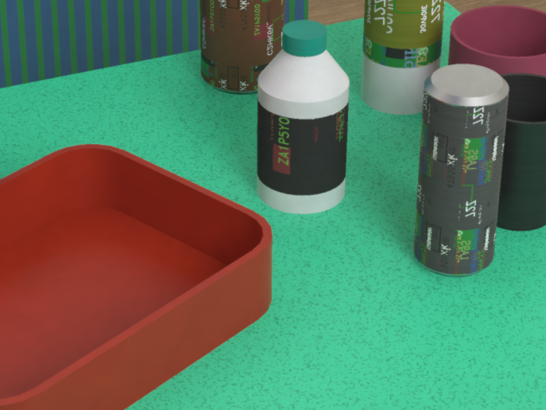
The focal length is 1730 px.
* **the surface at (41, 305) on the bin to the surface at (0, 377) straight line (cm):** 7.7
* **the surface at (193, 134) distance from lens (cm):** 129.9
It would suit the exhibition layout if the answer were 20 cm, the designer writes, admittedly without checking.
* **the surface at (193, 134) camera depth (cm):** 129.9
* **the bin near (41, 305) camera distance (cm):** 110.5
